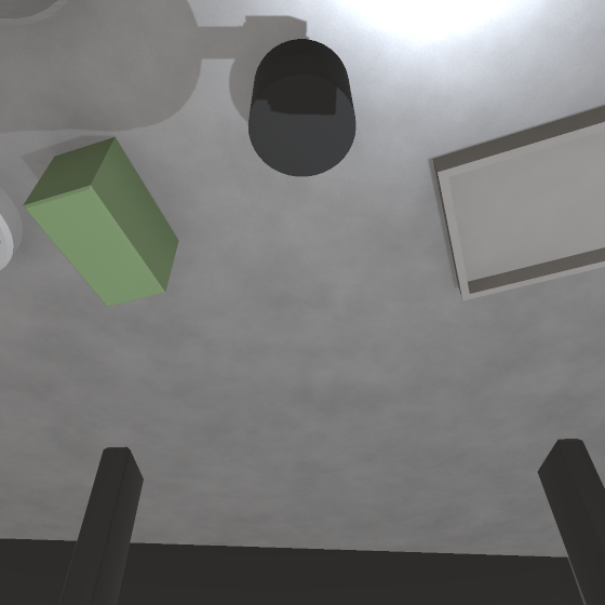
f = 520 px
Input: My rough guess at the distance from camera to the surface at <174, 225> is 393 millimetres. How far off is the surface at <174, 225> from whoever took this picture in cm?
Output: 35.7 cm.
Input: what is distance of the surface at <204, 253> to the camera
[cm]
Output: 37.5 cm.
